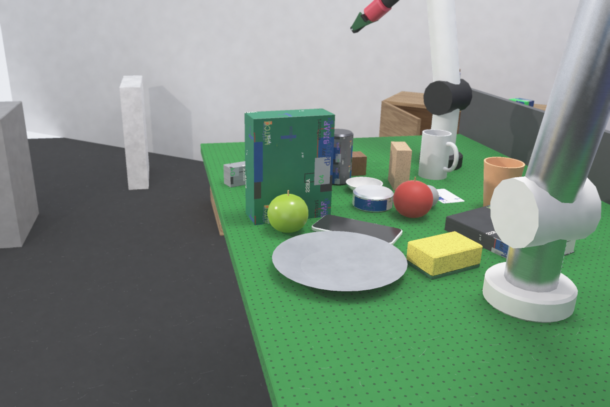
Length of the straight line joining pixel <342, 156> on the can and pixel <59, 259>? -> 215.5 cm
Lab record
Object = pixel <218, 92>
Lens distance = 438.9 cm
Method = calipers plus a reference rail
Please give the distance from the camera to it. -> 438.9 cm
